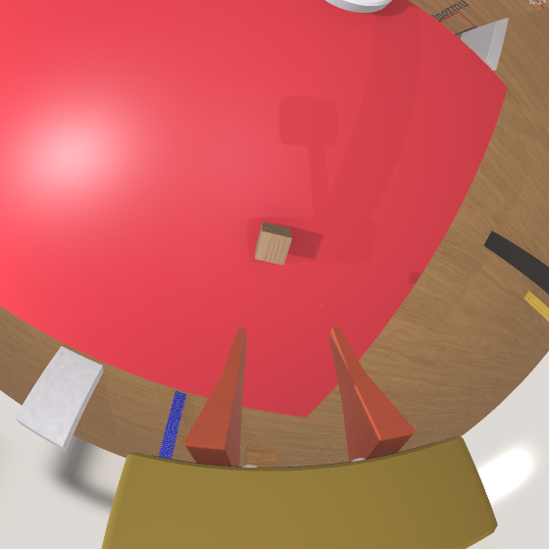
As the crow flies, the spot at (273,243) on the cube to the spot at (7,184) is 15.2 inches.
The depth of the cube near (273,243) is 9.2 inches.
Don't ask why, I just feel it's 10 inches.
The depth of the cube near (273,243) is 9.2 inches.
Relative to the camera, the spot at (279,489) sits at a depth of 2.1 inches.
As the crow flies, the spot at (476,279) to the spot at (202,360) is 73.2 inches.
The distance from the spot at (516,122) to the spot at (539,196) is 24.5 inches.
